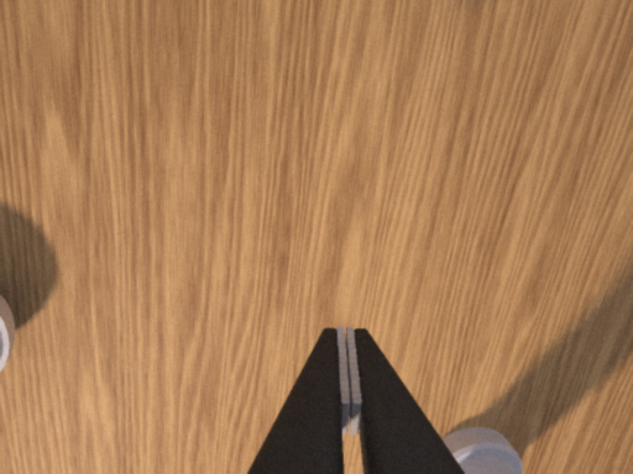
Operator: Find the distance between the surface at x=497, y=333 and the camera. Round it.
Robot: Approximately 0.31 meters
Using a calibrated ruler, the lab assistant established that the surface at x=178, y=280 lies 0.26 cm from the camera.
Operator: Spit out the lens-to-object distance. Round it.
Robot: It looks closer to 0.26 meters, so I'd double-check that 0.26 cm.
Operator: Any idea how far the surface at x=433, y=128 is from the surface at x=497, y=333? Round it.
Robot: Approximately 0.18 meters
